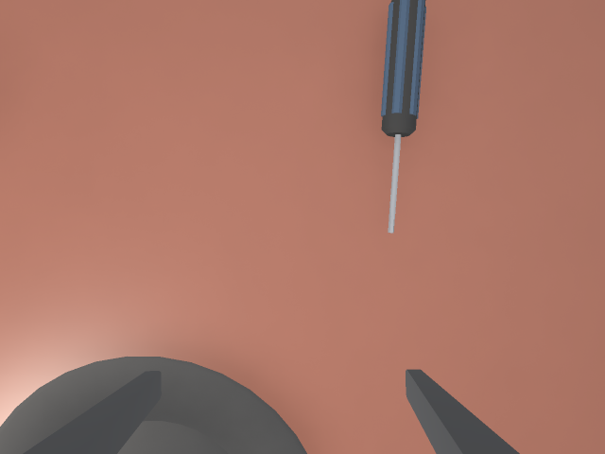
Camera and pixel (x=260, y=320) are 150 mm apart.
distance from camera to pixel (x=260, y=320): 150 mm
